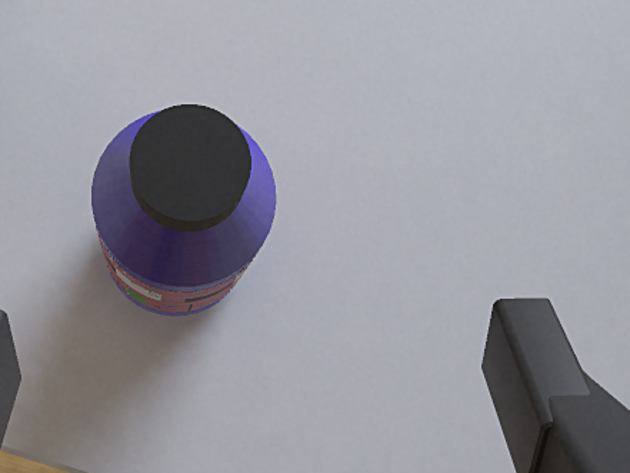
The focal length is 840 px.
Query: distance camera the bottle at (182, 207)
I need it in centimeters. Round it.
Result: 20 centimeters.
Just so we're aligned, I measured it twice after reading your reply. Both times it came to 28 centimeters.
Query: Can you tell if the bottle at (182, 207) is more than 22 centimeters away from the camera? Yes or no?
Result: Yes.
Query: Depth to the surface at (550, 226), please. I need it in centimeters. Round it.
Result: 47 centimeters.
